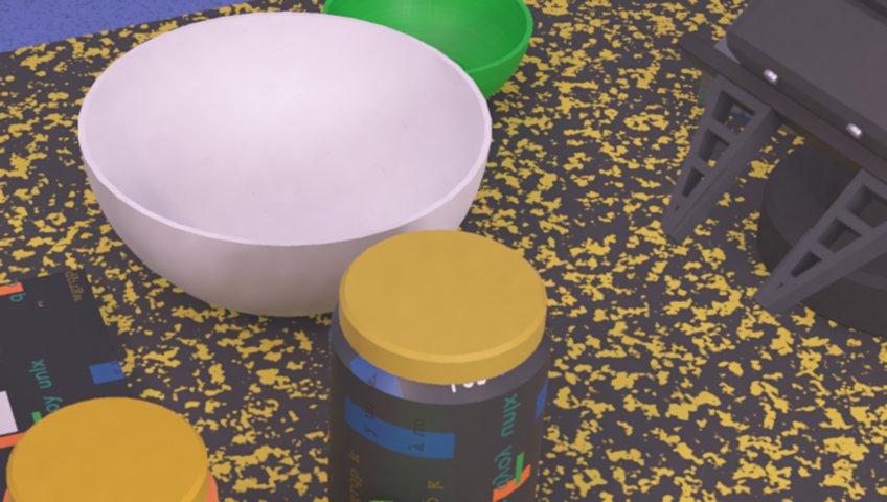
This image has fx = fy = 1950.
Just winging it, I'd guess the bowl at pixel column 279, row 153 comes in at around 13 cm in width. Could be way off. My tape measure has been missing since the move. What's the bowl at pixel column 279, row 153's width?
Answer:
18.2 cm
